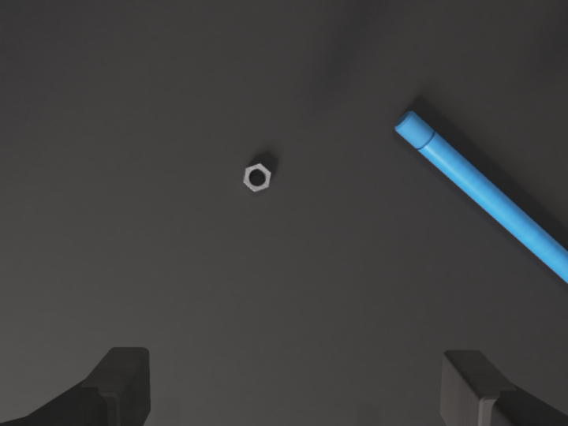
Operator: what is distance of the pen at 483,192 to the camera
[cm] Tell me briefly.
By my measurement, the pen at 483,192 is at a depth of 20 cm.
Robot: 20 centimeters.
